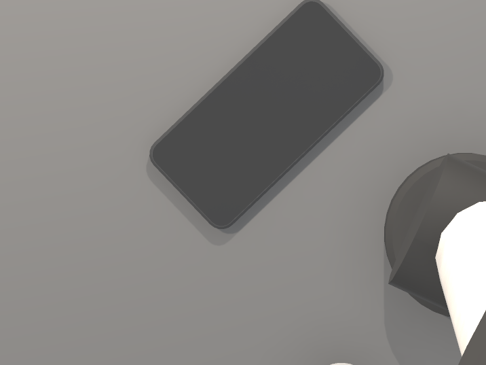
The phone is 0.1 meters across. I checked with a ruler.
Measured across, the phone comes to 0.1 meters.
